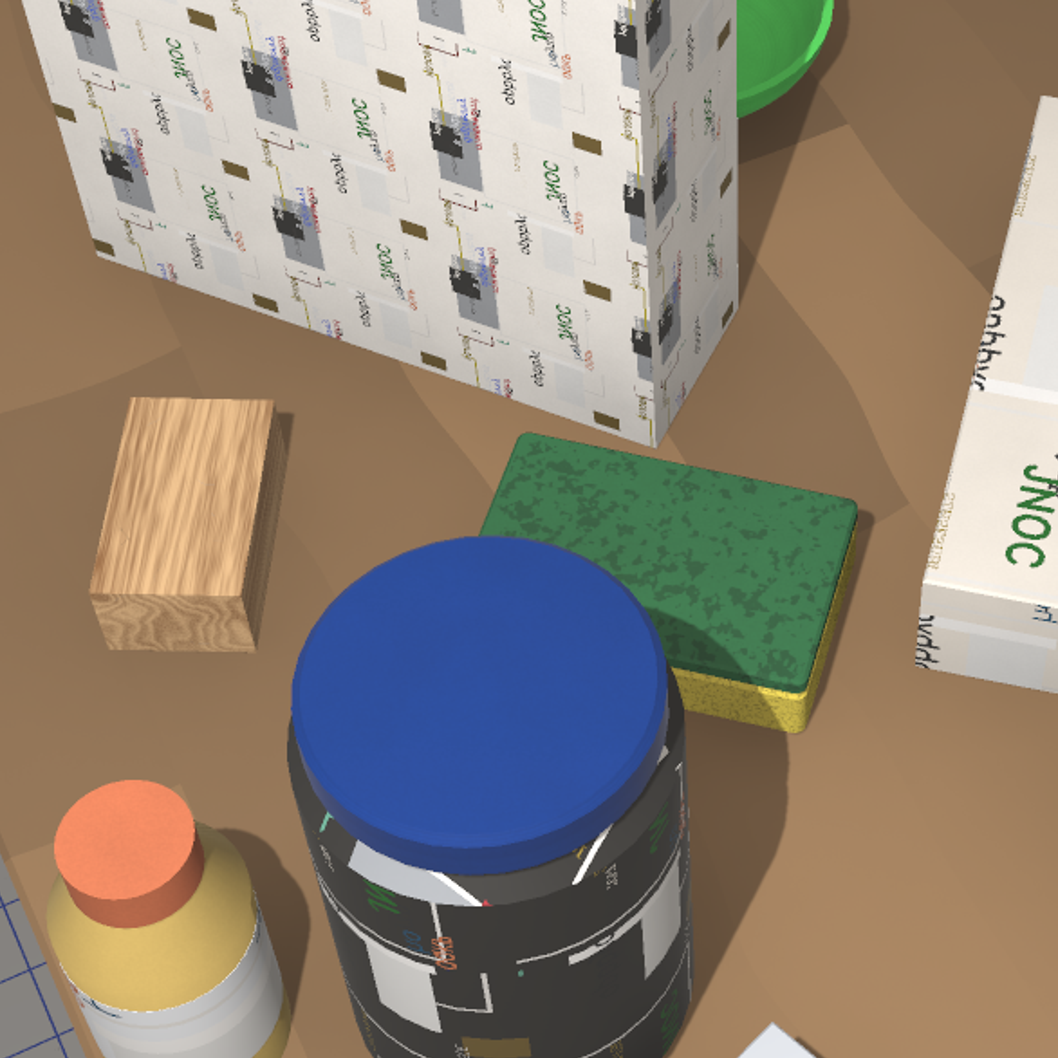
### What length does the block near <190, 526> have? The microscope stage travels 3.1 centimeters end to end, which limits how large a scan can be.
7.2 centimeters

